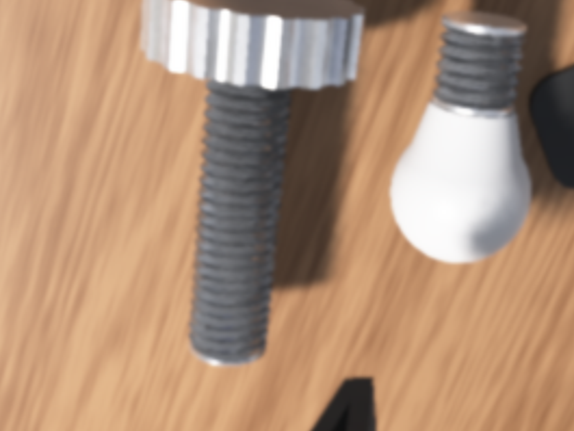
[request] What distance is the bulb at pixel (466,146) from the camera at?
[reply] Around 7.5 inches.
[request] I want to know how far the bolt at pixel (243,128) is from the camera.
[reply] It's about 7.3 inches away.
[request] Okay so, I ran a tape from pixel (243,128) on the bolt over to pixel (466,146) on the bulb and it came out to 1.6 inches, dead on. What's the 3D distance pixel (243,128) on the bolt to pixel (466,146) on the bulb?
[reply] It comes to 1.6 inches.
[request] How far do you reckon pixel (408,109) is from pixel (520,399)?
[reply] Straight line: 3 inches.
